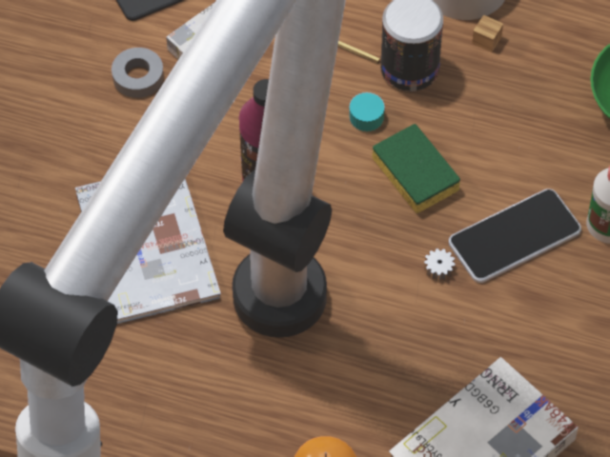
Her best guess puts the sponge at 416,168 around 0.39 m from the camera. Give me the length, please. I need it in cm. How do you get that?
Distance from the camera ≈ 268.7 cm
Endpoints: (391, 136), (440, 199)
Size in the image = √((440 − 391)² + (199 − 136)²) = 80 px
Focal length ≈ 2210 px
Physical size = distance from the camera × size in the image ÷ focal length = 268.7 × 80 ÷ 2210 = 9.7 cm
